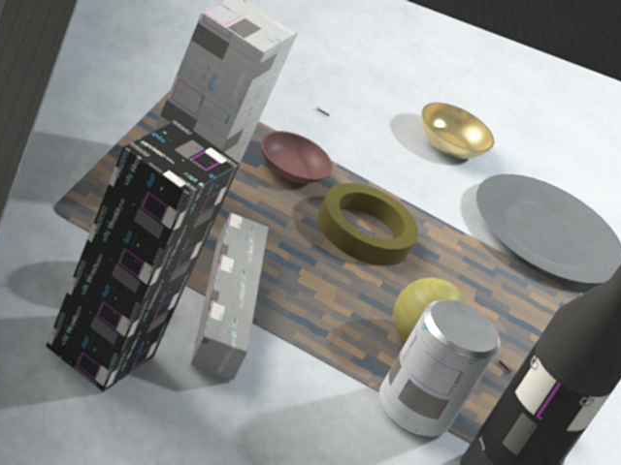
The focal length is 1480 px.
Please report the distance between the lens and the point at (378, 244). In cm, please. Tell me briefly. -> Roughly 153 centimetres from the viewpoint.
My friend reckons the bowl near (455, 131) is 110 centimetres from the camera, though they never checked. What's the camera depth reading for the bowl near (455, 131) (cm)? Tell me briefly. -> Roughly 182.2 centimetres from the viewpoint.
